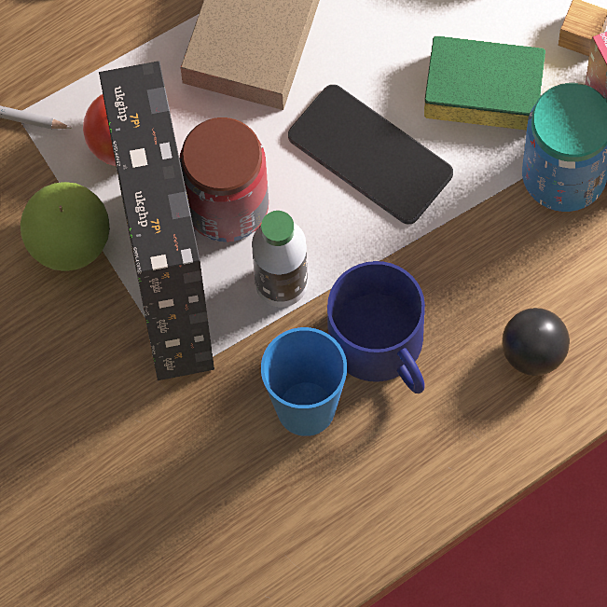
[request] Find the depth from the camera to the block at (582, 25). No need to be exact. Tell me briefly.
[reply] 3.1 m.
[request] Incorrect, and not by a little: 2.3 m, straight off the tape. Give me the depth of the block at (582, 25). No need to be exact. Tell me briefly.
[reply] Depth: 2.3 m.
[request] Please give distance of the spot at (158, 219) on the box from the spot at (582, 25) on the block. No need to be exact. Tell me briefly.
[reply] It comes to 0.4 m.
